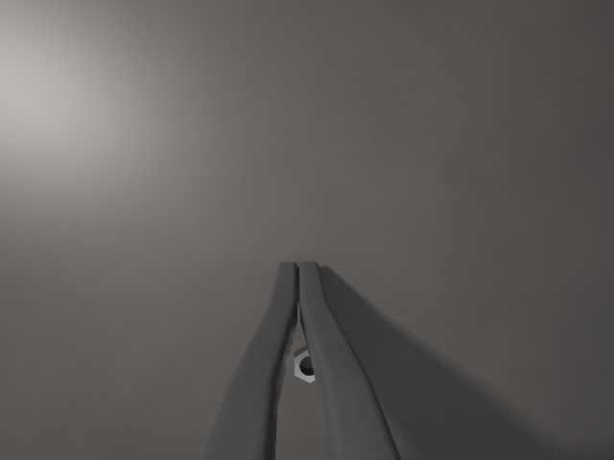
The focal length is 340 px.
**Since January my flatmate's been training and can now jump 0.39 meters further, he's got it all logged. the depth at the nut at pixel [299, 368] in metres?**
0.143 meters.

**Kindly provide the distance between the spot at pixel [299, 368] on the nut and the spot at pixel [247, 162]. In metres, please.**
Approximately 0.091 meters.

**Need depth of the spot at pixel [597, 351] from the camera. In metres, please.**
It's 0.156 meters away.

